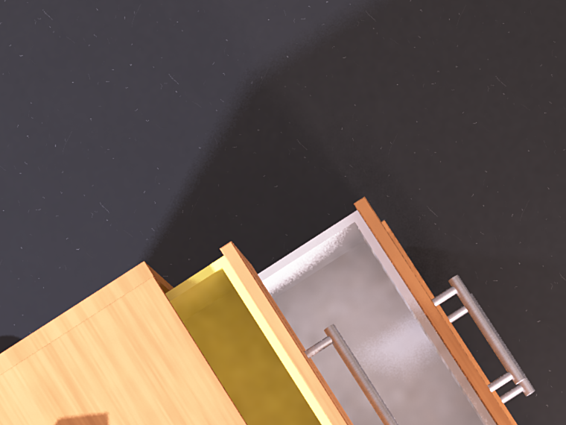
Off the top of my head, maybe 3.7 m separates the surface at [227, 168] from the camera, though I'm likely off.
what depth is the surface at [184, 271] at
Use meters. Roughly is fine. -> 2.9
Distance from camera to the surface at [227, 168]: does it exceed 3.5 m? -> no
